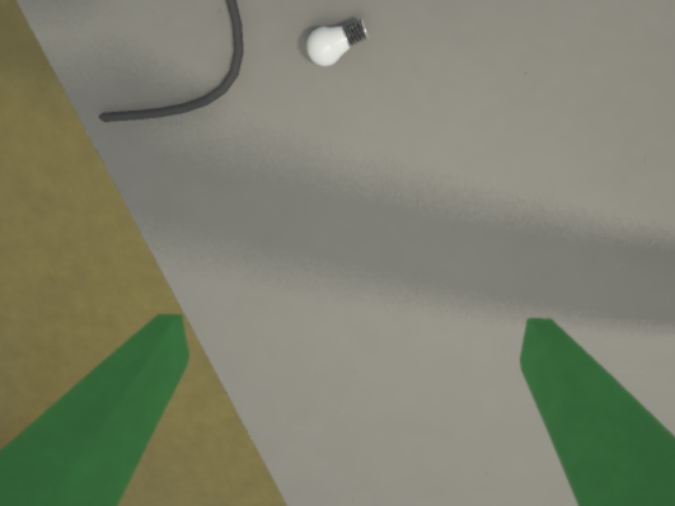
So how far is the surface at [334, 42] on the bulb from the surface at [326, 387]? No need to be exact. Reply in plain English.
The straight-line distance between the surface at [334, 42] on the bulb and the surface at [326, 387] is 12 inches.
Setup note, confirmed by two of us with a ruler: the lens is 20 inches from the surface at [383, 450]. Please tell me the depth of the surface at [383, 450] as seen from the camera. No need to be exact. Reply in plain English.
The range from the camera to the surface at [383, 450] is 20 inches.
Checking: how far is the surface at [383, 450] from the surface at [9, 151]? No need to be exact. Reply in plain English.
The segment joining the surface at [383, 450] and the surface at [9, 151] has a length of 54 inches.
